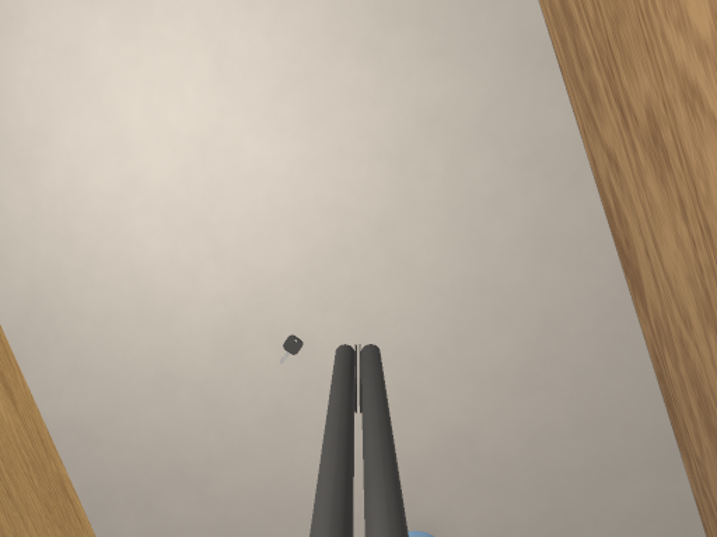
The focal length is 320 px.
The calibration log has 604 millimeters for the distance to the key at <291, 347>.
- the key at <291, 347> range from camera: 604 millimeters
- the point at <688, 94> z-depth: 457 millimeters
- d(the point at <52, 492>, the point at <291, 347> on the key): 2578 millimeters
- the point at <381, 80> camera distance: 559 millimeters
